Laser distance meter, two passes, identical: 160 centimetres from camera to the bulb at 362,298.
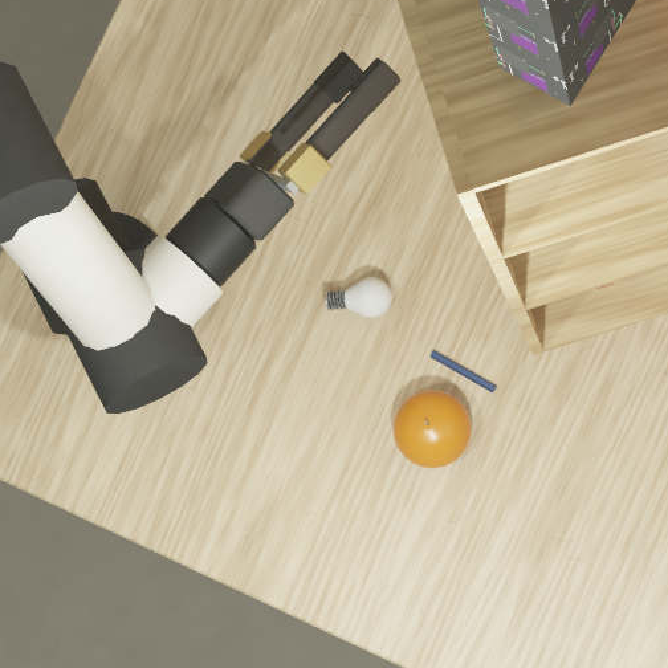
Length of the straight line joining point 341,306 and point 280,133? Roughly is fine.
about 15 centimetres
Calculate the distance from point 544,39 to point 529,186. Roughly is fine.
about 27 centimetres
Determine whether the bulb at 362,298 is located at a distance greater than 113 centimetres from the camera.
yep
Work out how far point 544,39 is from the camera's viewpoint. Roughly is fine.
about 101 centimetres
